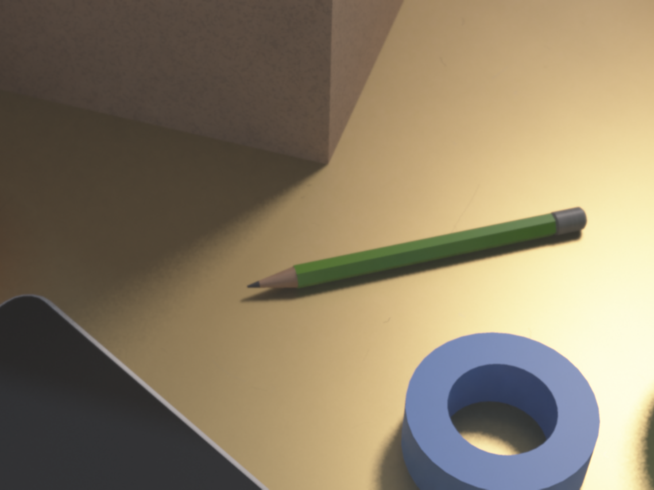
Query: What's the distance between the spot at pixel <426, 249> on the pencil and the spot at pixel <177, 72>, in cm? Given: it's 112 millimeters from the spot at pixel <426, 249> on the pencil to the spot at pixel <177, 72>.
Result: 11.2 centimeters
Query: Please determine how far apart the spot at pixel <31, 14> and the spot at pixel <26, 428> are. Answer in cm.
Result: 16.1 centimeters
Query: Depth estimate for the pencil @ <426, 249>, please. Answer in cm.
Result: 40.6 centimeters
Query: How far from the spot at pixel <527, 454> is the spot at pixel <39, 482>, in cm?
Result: 13.8 centimeters
